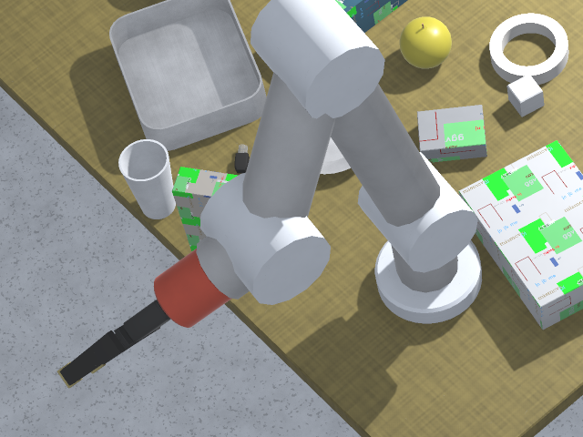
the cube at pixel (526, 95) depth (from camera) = 3.36 m.
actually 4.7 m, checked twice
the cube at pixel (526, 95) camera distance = 4.7 m.
